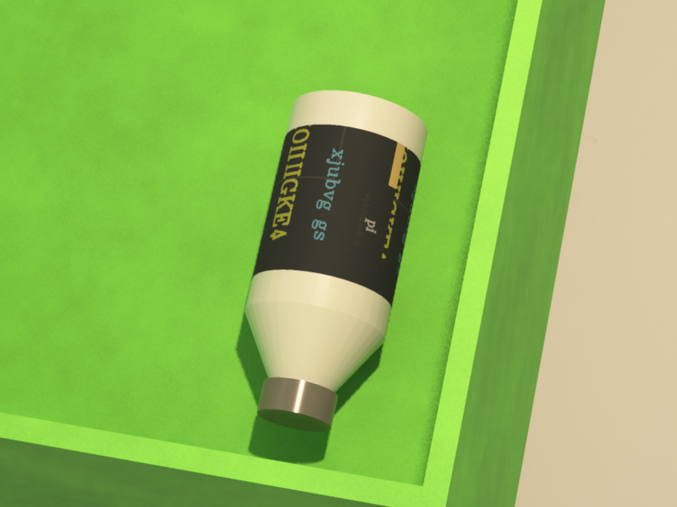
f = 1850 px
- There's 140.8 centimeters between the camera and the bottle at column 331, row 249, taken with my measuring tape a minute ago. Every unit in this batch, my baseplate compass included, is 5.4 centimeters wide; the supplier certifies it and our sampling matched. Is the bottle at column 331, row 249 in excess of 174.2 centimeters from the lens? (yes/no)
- no
